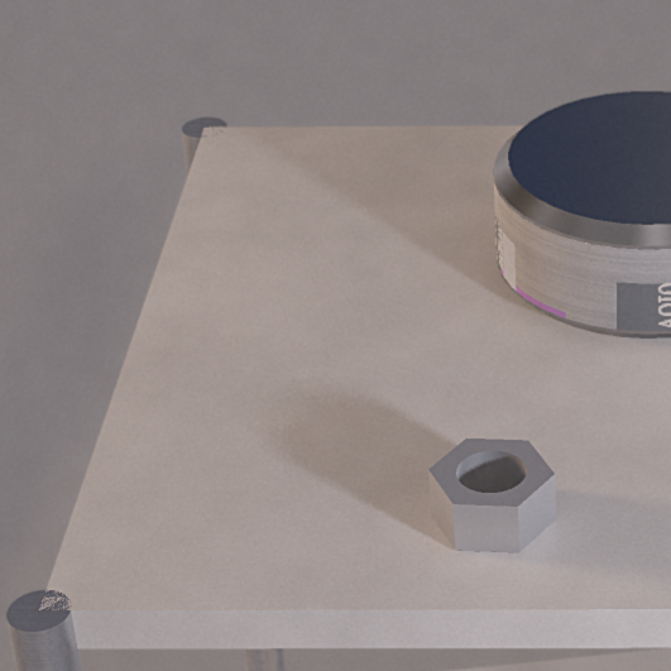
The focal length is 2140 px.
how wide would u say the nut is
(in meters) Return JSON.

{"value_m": 0.029}

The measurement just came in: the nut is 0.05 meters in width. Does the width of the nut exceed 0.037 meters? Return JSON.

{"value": true}

